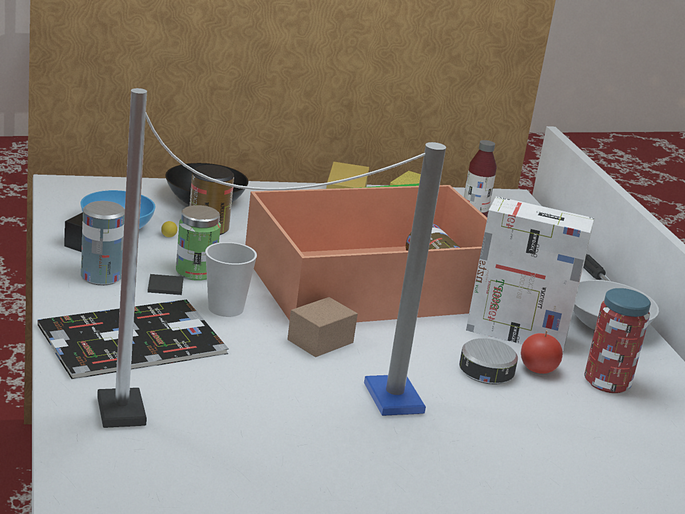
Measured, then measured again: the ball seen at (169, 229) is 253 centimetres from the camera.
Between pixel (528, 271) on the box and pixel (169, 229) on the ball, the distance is 77 centimetres.
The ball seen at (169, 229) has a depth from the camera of 253 centimetres.
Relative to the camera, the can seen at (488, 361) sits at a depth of 215 centimetres.
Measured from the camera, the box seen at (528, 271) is 225 centimetres away.
